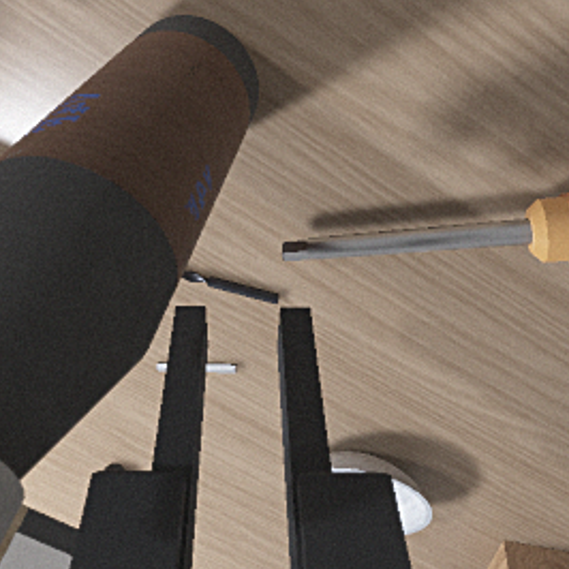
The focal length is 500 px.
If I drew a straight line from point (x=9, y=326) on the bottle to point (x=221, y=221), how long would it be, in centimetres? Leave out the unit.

13.4

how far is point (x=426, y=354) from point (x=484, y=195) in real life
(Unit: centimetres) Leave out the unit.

8.7

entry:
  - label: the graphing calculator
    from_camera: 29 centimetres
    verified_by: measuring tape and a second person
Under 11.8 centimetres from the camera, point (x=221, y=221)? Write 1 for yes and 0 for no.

0

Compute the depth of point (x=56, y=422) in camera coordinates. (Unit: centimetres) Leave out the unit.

7.3

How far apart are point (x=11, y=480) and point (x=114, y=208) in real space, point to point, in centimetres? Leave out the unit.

4.2

